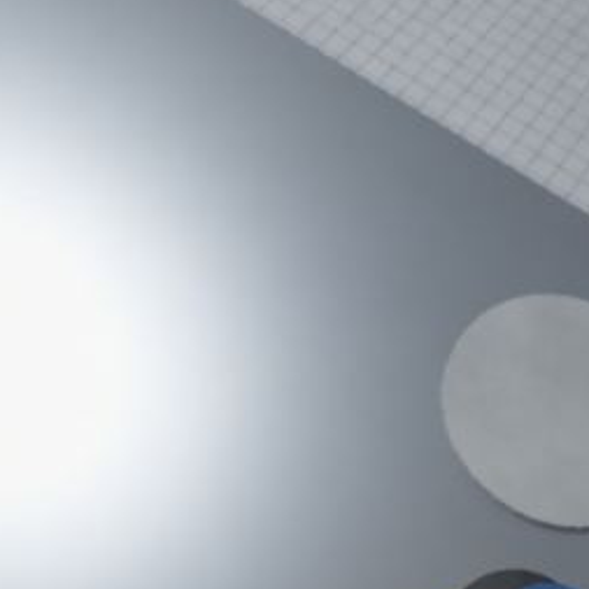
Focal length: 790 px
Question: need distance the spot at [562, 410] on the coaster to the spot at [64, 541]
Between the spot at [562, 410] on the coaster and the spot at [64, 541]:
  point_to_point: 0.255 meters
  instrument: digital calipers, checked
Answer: 0.255 meters

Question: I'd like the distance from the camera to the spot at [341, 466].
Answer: 0.396 meters

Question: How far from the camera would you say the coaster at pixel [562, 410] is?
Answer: 0.405 meters

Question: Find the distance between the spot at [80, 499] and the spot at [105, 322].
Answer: 0.094 meters

